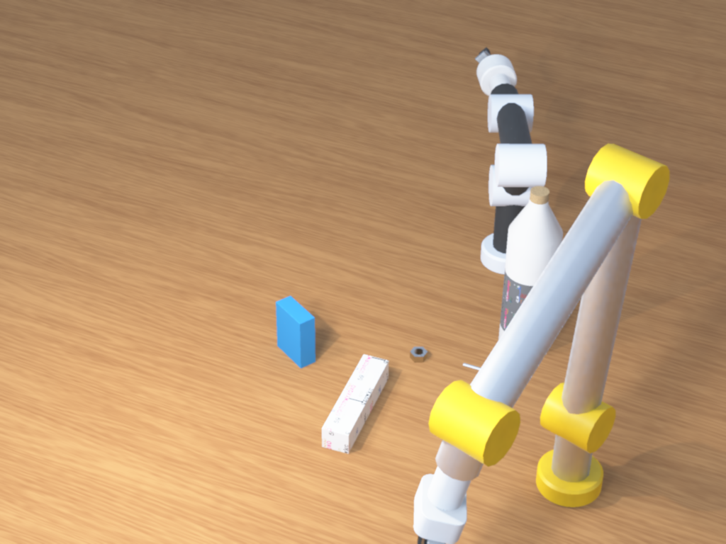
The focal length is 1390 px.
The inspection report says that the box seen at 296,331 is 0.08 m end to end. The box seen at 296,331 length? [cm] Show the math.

Real size ≈ 8.0 cm (your figure)
No estimate is needed, so the answer is 8.0 cm.
